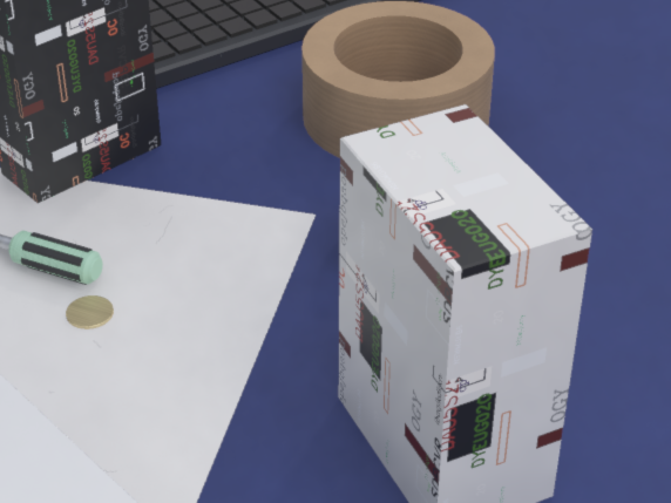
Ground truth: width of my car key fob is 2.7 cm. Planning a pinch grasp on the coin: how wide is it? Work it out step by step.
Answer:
Distance from the camera ~ 70.0 cm
Edges: (66, 312), (113, 312)
Size in the image = 113 - 66 = 47 px
Focal length ~ 1380 px
Real size = distance from the camera * size in the image / focal length = 70.0 * 47 / 1380 = 2.4 cm
